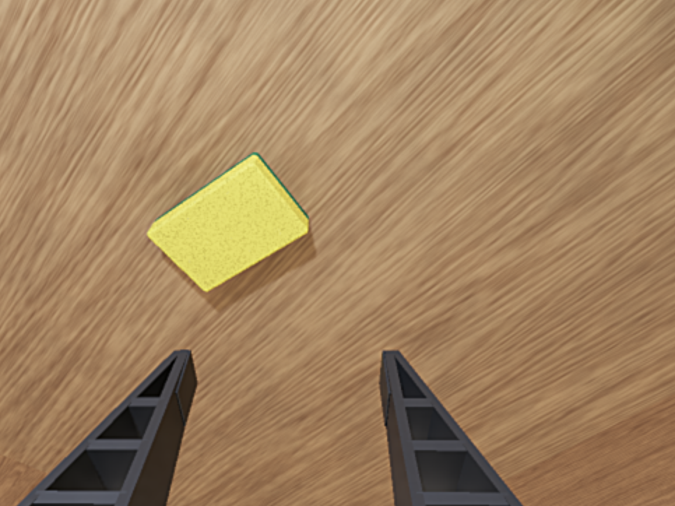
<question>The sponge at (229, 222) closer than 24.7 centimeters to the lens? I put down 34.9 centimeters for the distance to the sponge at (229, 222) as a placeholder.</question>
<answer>no</answer>
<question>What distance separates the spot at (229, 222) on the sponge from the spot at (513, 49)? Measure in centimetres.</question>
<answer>about 23.7 centimeters</answer>
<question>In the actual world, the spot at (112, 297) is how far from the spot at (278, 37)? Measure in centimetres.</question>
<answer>about 28 centimeters</answer>
